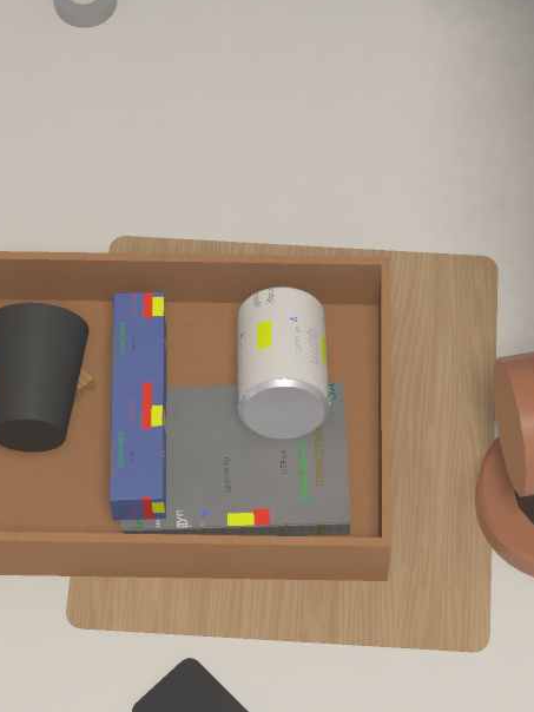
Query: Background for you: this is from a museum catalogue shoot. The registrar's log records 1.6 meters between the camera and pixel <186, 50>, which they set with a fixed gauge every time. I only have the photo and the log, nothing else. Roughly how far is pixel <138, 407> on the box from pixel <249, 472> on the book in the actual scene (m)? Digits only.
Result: 0.08
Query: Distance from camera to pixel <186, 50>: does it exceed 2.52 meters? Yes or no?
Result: No
